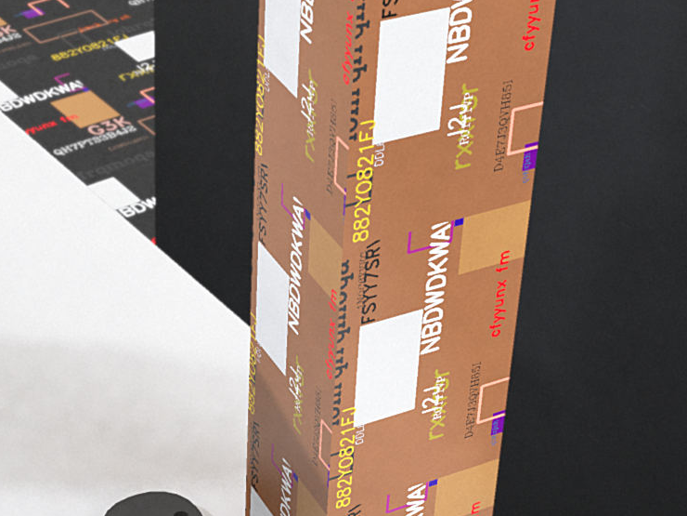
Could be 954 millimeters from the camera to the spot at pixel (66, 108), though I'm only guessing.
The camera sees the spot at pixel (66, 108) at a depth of 1926 millimeters.
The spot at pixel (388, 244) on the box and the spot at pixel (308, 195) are 20 millimeters apart.
